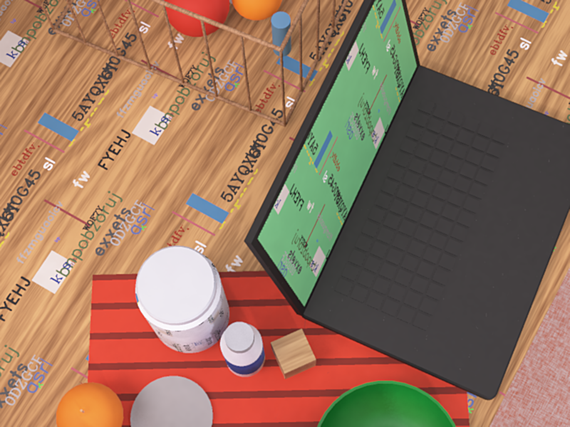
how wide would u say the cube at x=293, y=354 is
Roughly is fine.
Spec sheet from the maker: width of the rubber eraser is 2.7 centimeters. 4 centimeters, roughly.
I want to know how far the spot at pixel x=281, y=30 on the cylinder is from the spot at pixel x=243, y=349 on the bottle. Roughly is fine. Roughly 40 centimeters.
